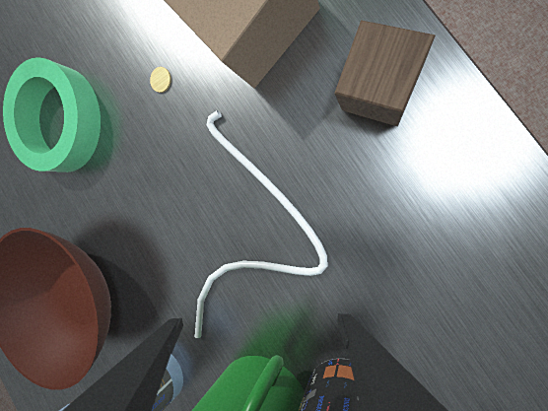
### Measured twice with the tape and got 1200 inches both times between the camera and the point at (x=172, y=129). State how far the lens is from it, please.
1200 inches can't be right. It looks like about 10.6 inches.

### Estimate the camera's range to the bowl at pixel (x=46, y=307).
roughly 13.3 inches

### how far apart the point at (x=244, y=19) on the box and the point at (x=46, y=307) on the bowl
roughly 15 inches

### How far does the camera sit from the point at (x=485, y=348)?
roughly 7.5 inches

